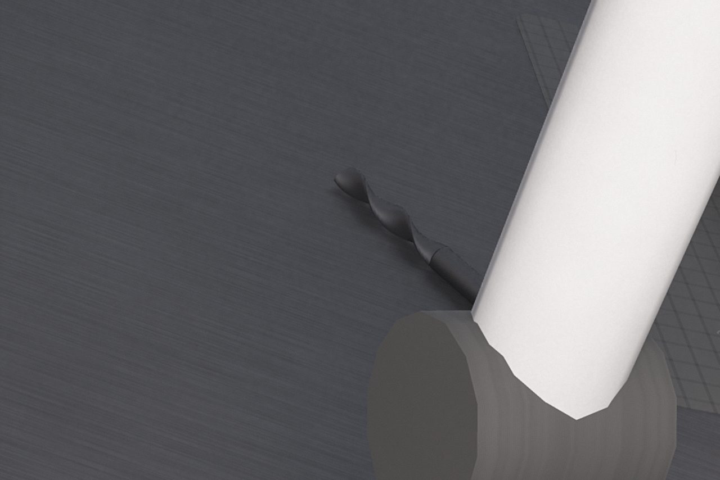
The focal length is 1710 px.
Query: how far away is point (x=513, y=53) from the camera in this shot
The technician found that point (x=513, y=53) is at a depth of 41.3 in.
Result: 41.3 in.
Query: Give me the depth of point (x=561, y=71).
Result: 41.3 in.
